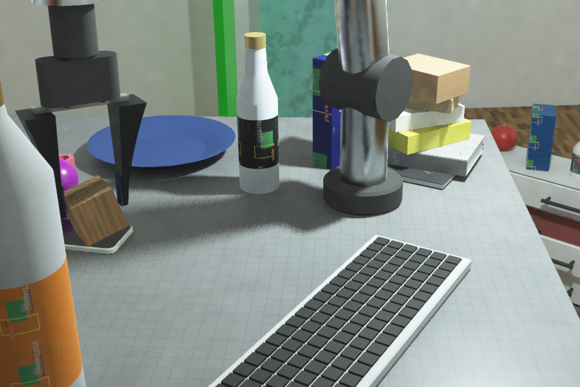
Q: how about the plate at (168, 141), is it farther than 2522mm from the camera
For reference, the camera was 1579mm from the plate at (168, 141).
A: no
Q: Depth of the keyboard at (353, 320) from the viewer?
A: 963mm
